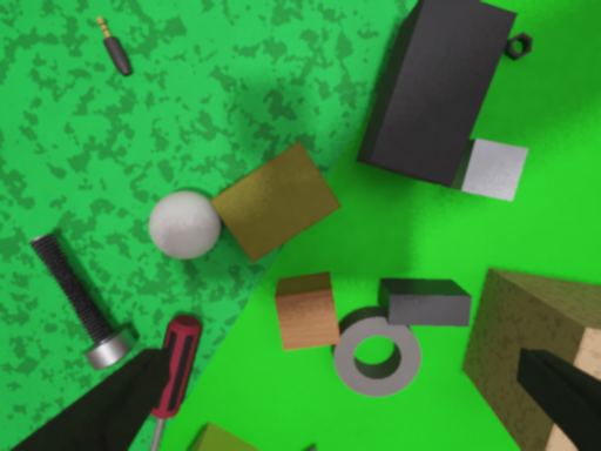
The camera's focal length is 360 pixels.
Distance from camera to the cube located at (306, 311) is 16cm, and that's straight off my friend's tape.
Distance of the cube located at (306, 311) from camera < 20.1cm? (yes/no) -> yes
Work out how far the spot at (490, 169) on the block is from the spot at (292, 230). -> 8.7cm
